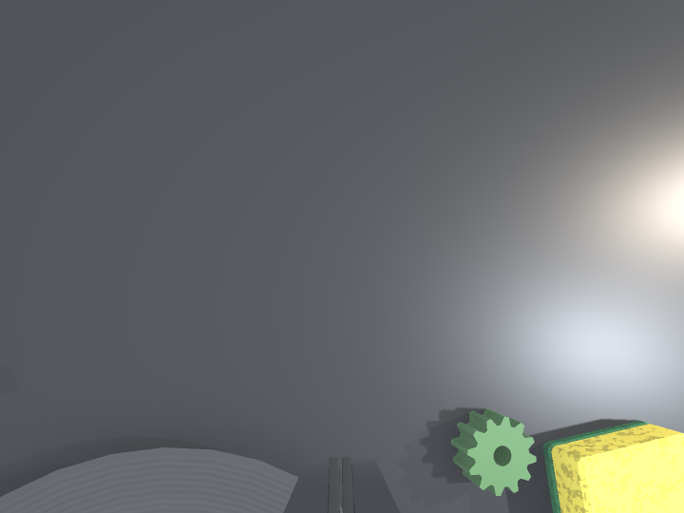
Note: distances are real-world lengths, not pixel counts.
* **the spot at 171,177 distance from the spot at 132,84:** 4.8 cm
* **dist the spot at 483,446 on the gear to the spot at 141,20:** 26.2 cm
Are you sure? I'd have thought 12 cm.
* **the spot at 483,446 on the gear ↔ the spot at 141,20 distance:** 26.2 cm
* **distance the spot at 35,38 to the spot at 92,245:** 9.9 cm
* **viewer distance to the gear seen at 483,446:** 22.1 cm
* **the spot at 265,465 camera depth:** 20.2 cm
